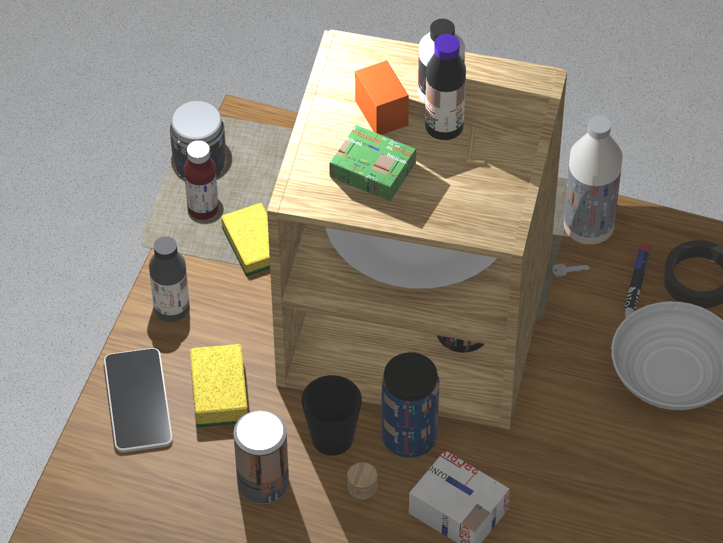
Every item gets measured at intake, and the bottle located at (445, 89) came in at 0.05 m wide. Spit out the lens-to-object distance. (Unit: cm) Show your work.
Physical size ≈ 5.0 cm (your figure)
Opposite edges: (426, 86), (464, 87)
Apparent size = √((464 − 426)² + (87 − 86)²) = 38 px
Focal length ≈ 2620 px
Distance from the camera = focal length × physical size / apparent size = 2620 × 5.0 / 38 = 344.7 cm
